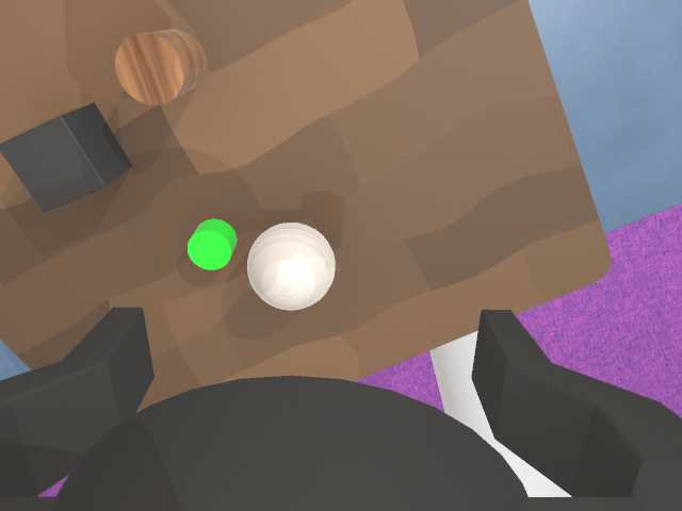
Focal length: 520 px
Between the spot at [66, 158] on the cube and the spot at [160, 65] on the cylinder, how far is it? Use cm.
~6 centimetres

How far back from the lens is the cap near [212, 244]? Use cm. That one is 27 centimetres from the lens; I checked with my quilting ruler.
27 centimetres

